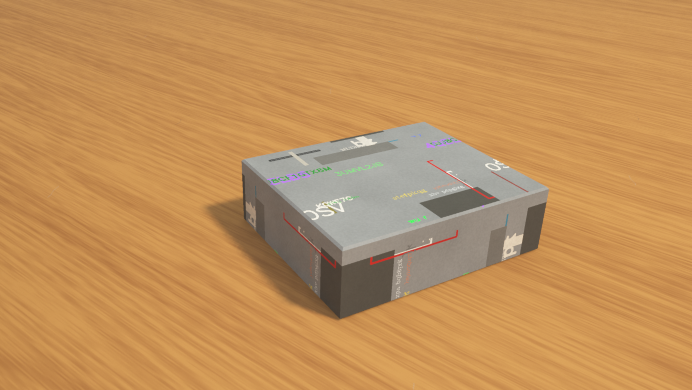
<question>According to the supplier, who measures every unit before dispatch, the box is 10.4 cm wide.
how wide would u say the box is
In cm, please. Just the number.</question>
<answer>10.4</answer>
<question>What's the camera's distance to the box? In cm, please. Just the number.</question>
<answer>22.6</answer>
